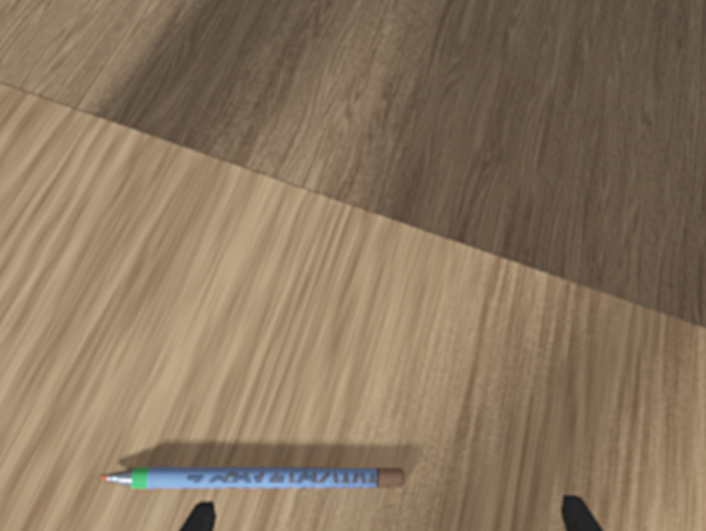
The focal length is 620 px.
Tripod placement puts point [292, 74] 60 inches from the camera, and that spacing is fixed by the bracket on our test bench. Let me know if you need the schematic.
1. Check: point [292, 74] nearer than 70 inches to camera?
Yes.
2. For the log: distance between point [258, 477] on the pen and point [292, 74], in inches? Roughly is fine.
Roughly 51 inches.
